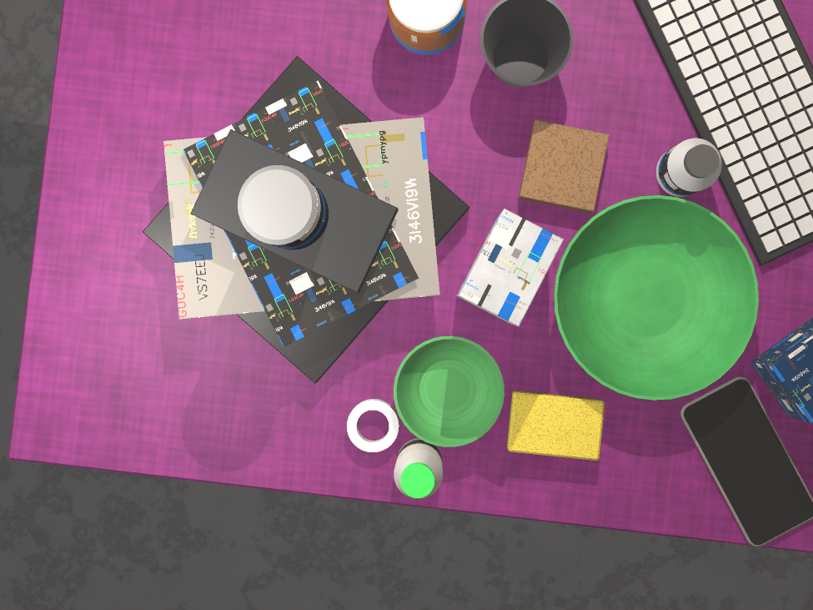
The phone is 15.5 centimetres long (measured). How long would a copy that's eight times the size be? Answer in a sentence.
It works out to 124 centimetres.
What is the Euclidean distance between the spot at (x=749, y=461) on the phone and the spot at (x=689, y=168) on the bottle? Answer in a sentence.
The distance from the spot at (x=749, y=461) on the phone to the spot at (x=689, y=168) on the bottle is 30.3 centimetres.
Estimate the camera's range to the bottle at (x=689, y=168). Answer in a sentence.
Measured from the camera, the bottle at (x=689, y=168) is 117.9 centimetres away.
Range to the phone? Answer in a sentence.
Along the camera's viewing axis, the phone is 127.3 centimetres out.
